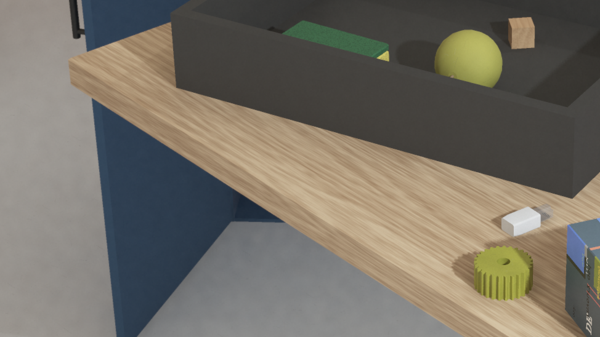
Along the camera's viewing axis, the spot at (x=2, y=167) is 3.58 meters out.
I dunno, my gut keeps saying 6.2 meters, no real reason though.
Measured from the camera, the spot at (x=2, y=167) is 3.58 meters away.
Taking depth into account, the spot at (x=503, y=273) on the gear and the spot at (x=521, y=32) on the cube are 0.41 meters apart.
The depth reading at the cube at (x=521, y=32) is 1.9 meters.
